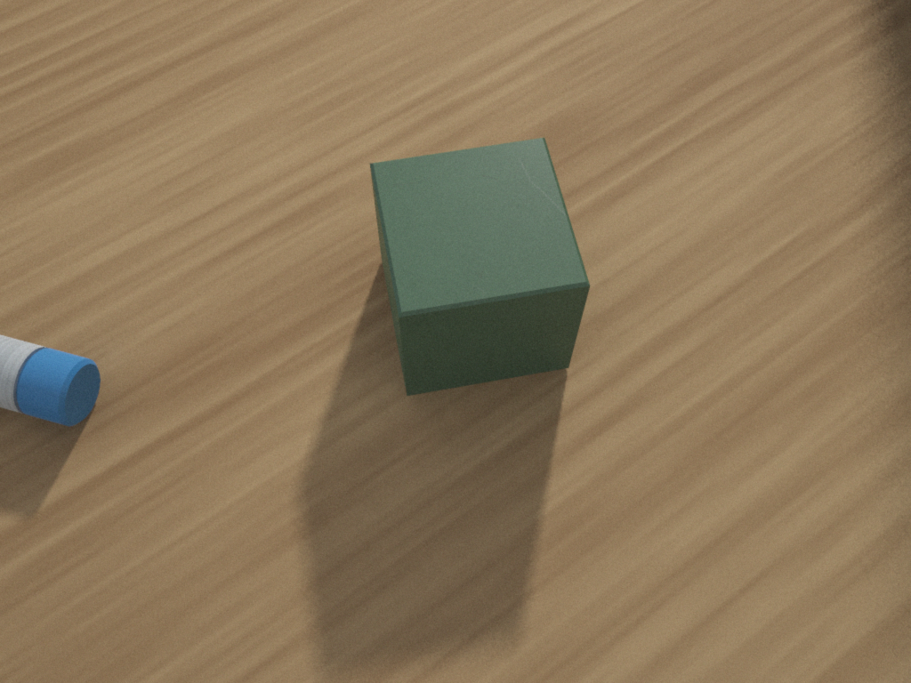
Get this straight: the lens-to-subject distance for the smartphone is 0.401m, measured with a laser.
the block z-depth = 0.192m
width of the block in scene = 0.042m
